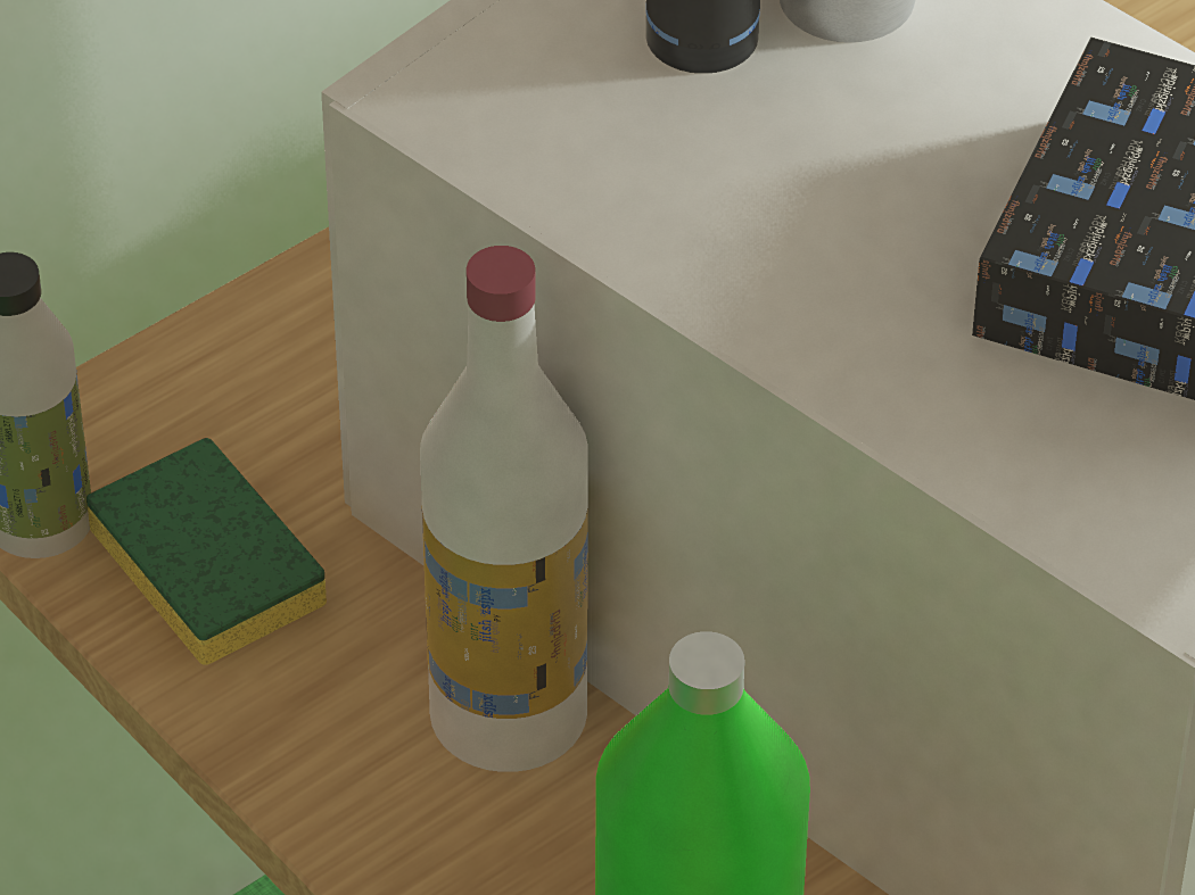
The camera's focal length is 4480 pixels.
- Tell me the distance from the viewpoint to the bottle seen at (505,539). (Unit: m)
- 2.01 meters
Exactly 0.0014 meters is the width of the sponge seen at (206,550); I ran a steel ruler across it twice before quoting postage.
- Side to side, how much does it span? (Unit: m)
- I think there's been a mix-up: it looks like 0.08 meters, not 0.0014 meters.
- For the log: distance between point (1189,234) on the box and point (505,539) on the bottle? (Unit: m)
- 0.34 meters
